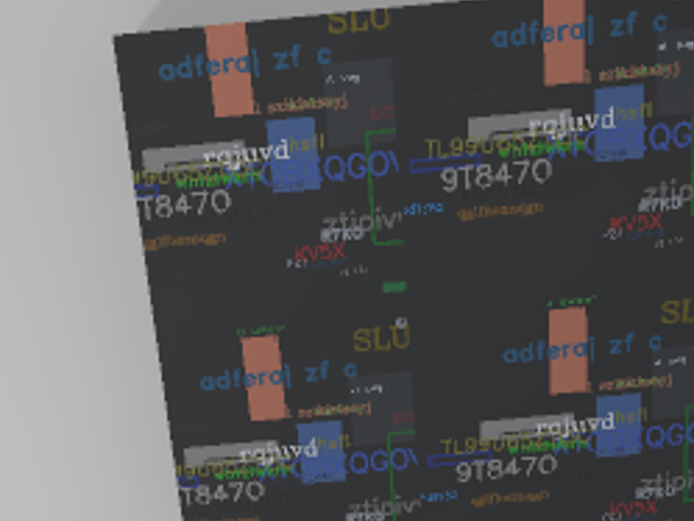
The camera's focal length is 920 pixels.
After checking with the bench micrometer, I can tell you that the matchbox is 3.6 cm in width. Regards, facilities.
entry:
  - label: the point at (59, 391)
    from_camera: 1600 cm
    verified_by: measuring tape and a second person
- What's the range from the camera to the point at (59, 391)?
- That 1600 cm doesn't fit this picture. I'd estimate 21.6 cm.
